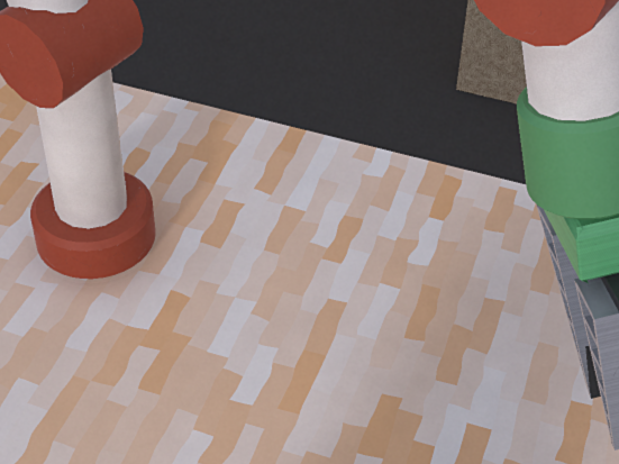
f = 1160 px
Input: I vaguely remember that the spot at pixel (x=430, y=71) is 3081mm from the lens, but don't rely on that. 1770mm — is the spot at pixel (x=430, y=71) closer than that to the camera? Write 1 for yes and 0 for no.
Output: 0
